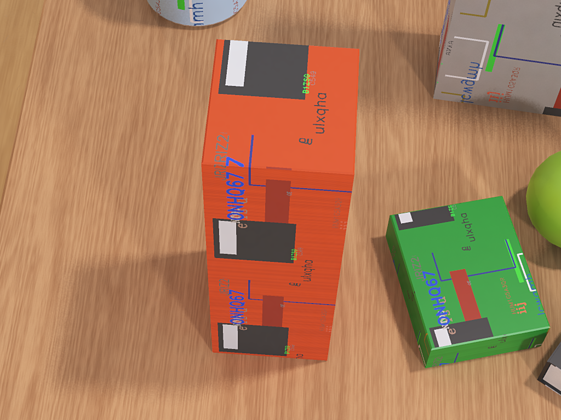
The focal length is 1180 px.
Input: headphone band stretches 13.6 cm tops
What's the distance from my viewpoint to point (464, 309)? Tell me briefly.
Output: Point (464, 309) sits about 66.6 cm away.
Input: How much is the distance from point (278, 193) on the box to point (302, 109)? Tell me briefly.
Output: Around 3.9 cm.
